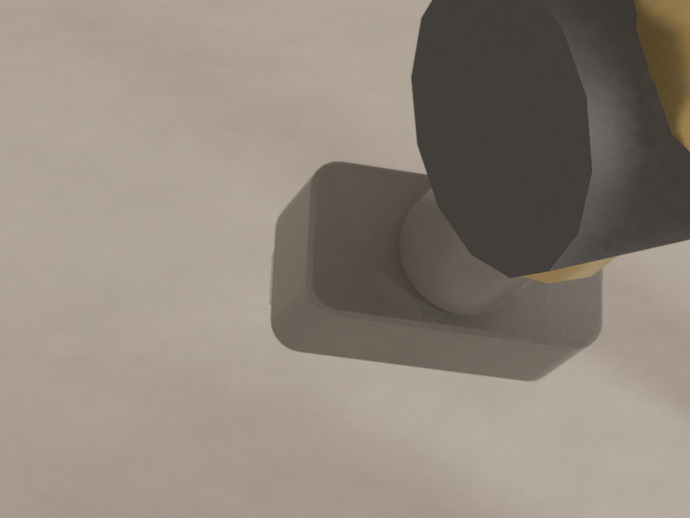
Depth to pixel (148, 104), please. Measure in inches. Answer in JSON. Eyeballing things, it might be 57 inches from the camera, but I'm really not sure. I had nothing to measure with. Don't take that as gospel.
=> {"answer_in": 62.8}
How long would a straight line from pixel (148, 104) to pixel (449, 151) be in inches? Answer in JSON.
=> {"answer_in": 36.9}
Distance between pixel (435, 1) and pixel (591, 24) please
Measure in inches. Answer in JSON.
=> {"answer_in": 2.4}
